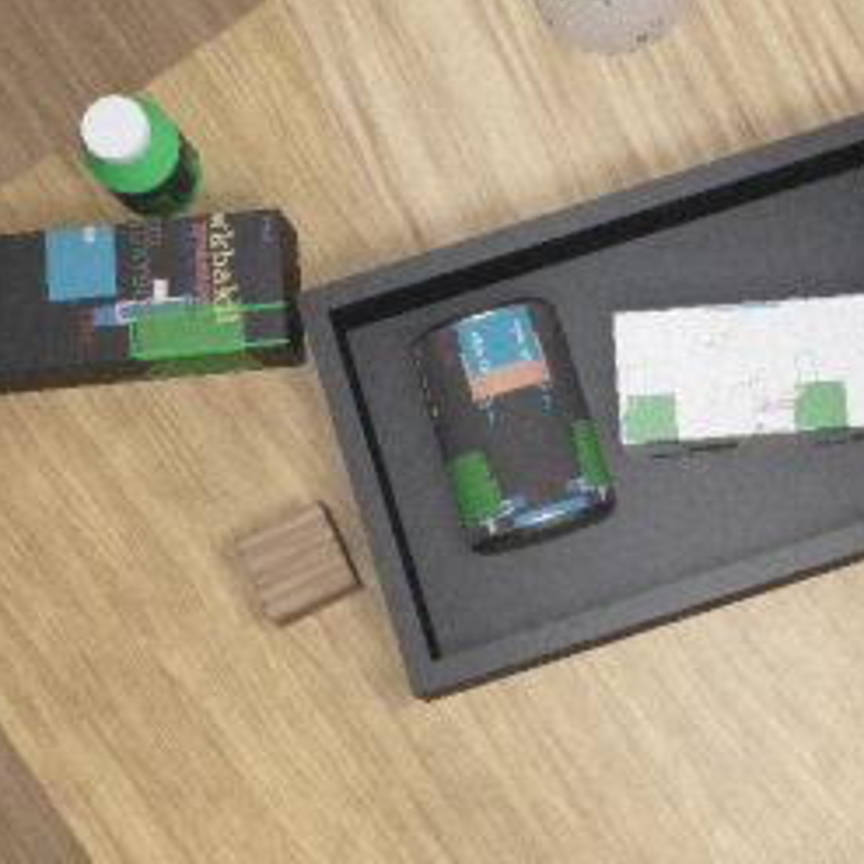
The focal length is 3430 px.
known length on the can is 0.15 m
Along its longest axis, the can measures 0.15 m.
